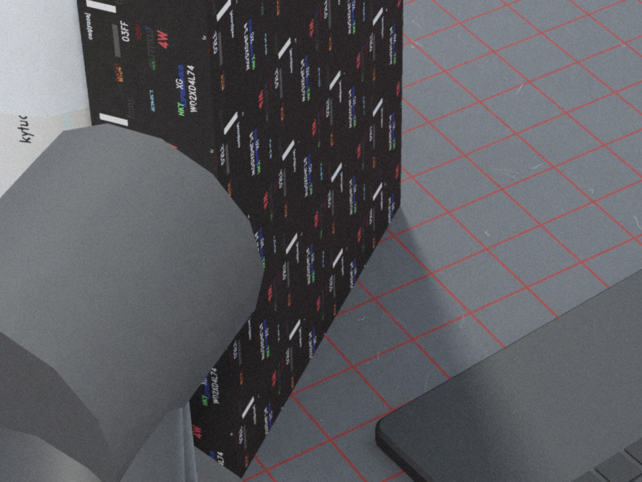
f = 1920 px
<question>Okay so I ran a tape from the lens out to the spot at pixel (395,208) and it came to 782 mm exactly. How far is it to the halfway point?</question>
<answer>391 mm</answer>
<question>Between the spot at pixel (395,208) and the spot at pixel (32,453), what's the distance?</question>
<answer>369 mm</answer>
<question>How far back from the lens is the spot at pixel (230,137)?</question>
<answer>586 mm</answer>
